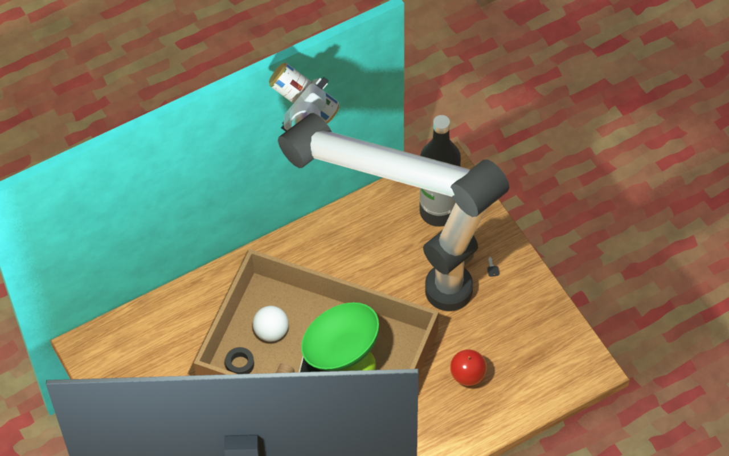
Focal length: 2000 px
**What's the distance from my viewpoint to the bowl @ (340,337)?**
The depth is 3.69m.

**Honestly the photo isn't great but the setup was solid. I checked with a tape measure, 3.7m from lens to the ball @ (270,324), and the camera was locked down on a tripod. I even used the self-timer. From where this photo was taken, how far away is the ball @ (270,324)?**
That's 3.7m.

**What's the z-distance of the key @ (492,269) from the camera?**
The camera is 3.83m from the key @ (492,269).

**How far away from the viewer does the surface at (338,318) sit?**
The camera is 3.7m from the surface at (338,318).

